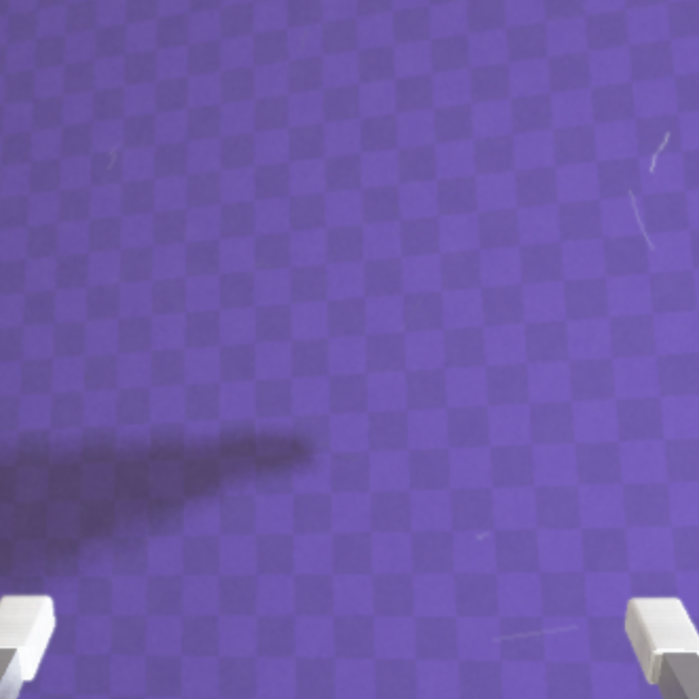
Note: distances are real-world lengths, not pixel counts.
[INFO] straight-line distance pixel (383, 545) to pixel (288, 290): 0.079 m
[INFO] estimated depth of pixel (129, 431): 0.293 m
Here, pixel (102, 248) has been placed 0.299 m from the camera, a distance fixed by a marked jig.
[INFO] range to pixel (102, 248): 0.299 m
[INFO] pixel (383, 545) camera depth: 0.262 m
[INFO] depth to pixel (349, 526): 0.265 m
